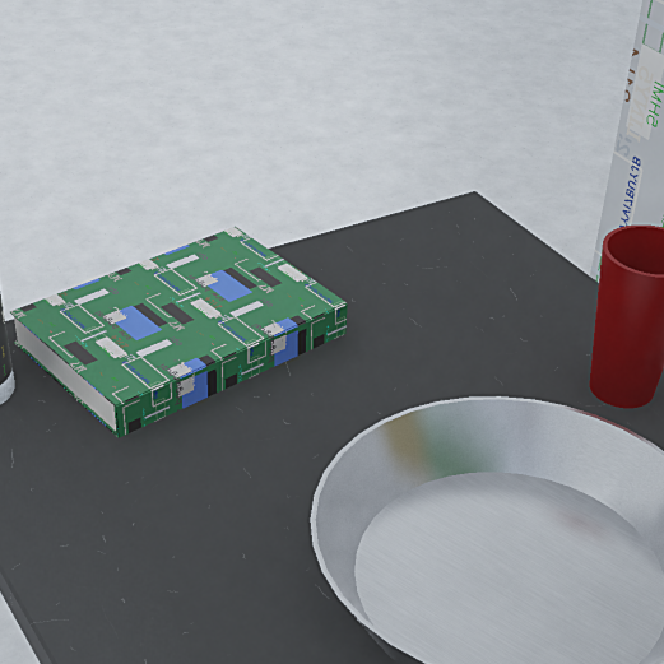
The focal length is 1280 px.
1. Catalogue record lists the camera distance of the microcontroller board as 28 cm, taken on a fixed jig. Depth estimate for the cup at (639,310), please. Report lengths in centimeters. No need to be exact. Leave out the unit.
83
